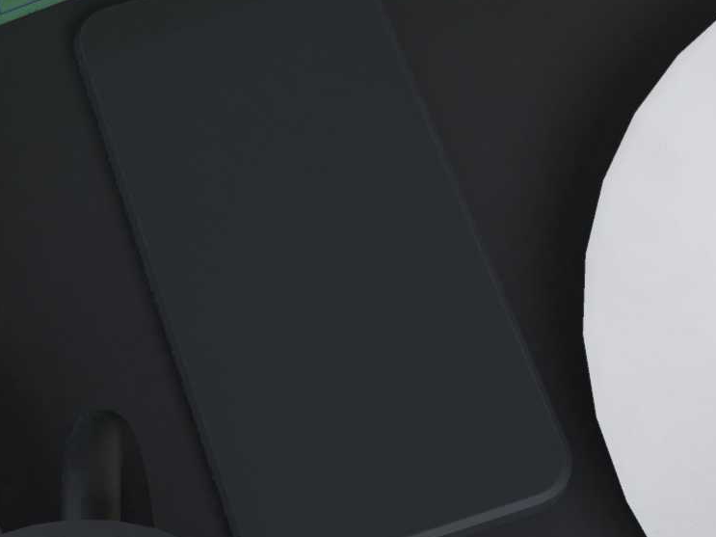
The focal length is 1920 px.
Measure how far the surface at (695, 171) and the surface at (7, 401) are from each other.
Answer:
16.4 cm.
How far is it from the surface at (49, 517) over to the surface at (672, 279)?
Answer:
14.7 cm.
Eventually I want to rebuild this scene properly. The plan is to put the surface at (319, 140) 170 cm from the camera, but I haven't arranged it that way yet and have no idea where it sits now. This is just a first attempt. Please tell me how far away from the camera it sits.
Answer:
45.3 cm.
